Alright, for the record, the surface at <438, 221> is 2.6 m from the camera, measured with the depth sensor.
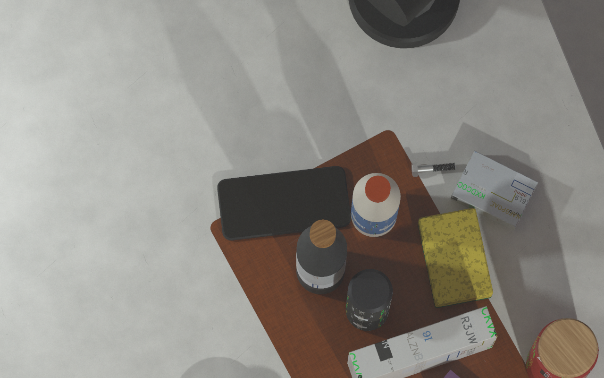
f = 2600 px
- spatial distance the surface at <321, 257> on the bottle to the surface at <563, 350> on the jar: 0.25 m.
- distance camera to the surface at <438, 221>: 2.6 m.
